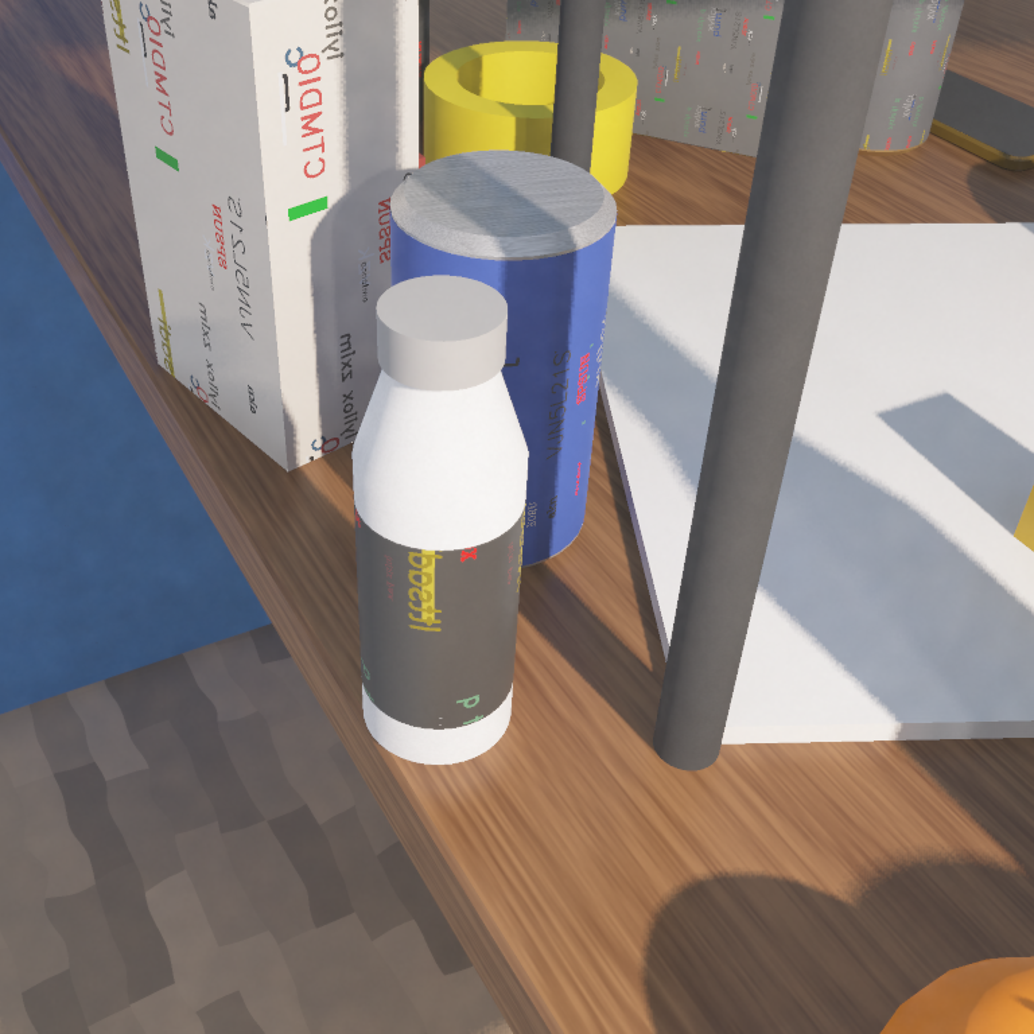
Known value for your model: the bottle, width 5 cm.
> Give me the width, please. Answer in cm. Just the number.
5
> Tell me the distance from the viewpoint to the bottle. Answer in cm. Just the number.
35.6
